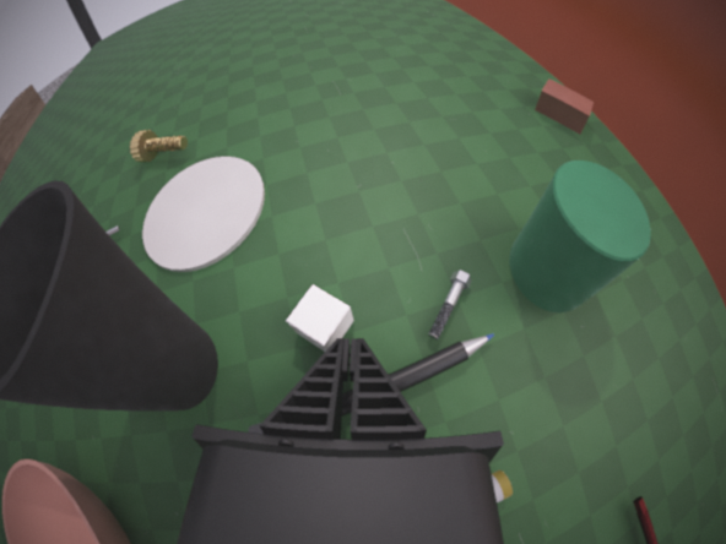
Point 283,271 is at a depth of 180 mm.
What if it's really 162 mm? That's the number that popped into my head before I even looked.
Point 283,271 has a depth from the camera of 180 mm.
